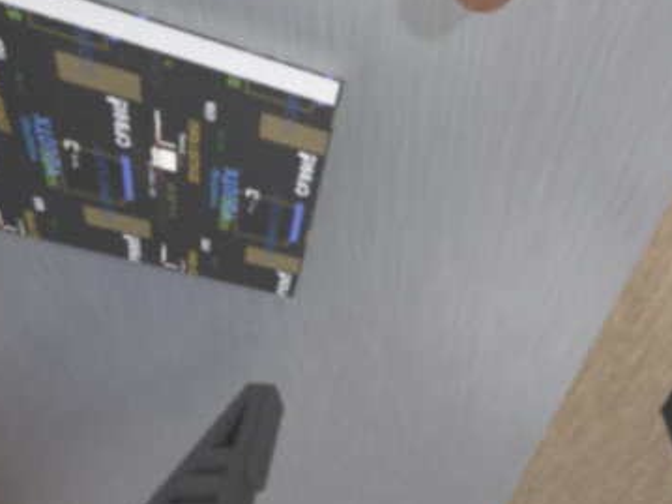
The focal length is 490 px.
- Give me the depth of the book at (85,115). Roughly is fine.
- 27 cm
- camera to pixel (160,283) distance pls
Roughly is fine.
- 40 cm
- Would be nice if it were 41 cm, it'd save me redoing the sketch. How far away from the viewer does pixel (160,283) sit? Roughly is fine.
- 40 cm
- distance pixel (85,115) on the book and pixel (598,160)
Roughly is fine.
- 28 cm
